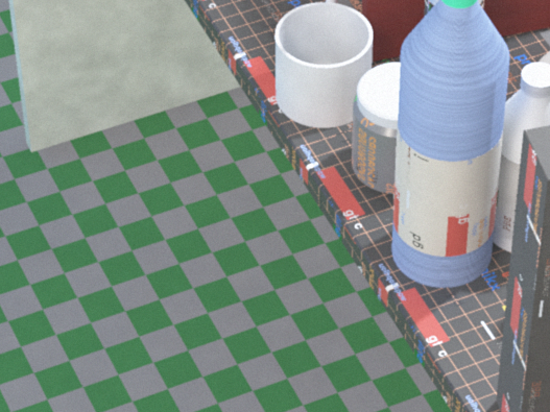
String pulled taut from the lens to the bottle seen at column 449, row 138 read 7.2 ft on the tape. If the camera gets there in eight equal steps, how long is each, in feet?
0.9 ft.
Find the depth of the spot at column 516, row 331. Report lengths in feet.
7 ft.
